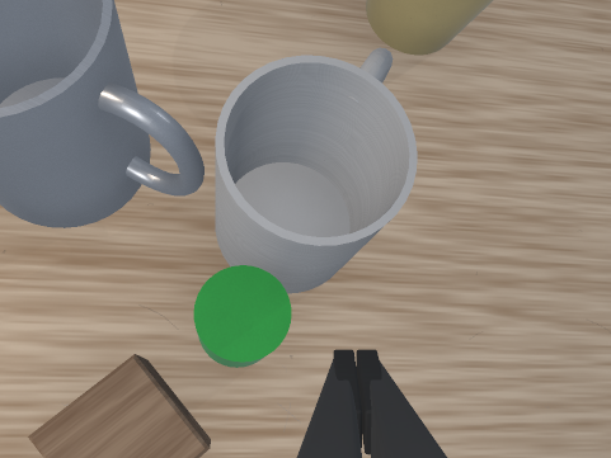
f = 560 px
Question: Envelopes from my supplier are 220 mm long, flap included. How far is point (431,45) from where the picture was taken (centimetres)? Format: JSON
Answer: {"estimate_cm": 32.3}

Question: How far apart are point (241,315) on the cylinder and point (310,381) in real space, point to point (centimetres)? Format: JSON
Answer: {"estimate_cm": 7.1}

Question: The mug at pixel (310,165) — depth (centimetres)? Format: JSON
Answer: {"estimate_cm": 29.7}

